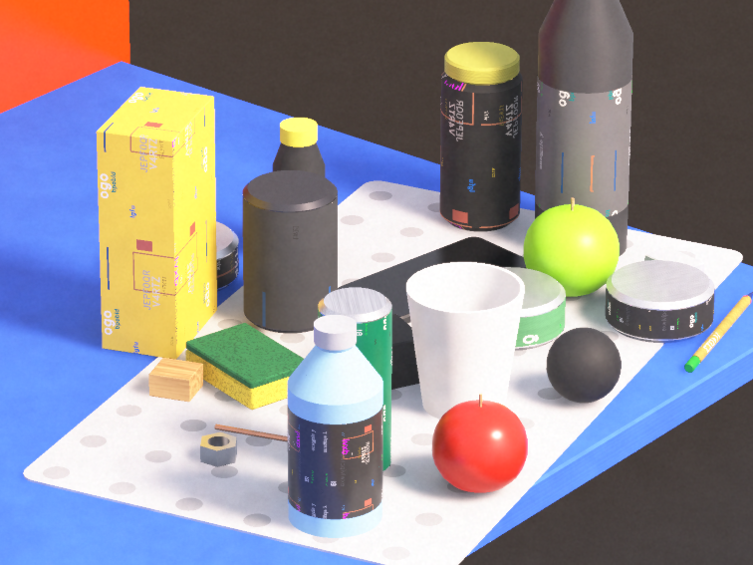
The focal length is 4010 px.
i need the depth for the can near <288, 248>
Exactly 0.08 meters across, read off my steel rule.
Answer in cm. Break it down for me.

Physical span ≈ 8.0 cm (from the question)
Edges: (243, 252), (337, 252)
Span in pixels = 337 − 243 = 94 px
Depth = focal length × physical span / span in pixels = 4010 × 8.0 / 94 = 341.3 cm
